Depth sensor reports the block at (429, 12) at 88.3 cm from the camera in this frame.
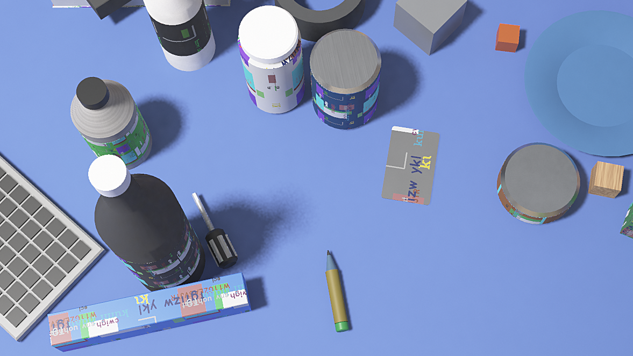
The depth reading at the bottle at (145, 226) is 69 cm.
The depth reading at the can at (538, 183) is 84.8 cm.
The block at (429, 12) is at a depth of 88.3 cm.
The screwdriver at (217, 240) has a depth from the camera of 84.9 cm.
